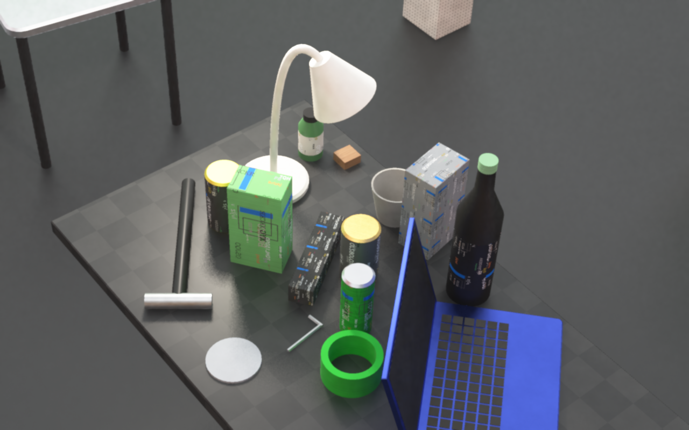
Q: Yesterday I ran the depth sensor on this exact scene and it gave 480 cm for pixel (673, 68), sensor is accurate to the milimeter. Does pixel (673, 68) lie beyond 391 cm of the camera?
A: Yes
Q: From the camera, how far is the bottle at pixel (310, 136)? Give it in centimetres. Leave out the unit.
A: 295
